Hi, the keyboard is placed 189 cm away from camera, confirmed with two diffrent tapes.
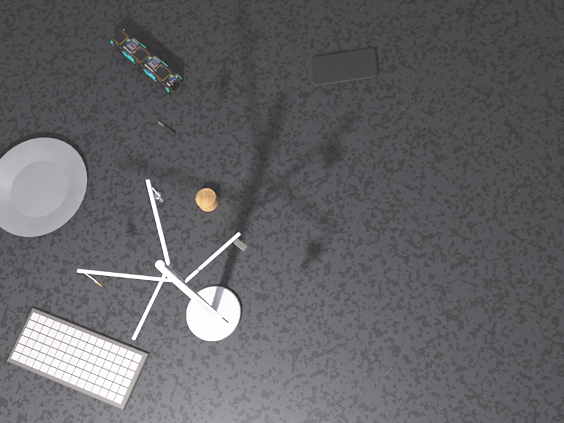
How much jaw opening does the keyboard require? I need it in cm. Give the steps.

Depth = 189.0 cm (as stated)
Opposite edges: (66, 385), (89, 330)
Size in pixels = sqrt((89 - 66)**2 + (385 - 330)**2) = 60 px
Focal length ~ 1050 px
Physical size = depth * size in pixels / focal length = 189.0 * 60 / 1050 = 10.8 cm
